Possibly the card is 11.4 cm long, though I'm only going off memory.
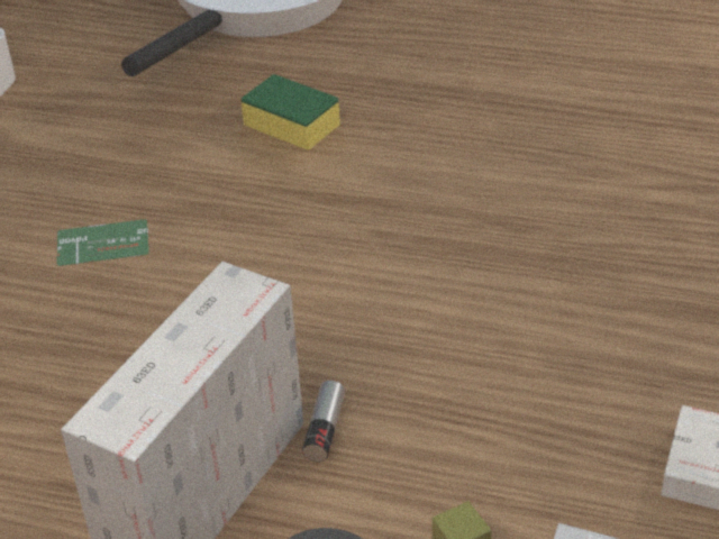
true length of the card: 8.6 cm
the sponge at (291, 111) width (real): 6.4 cm
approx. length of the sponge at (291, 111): 9.7 cm
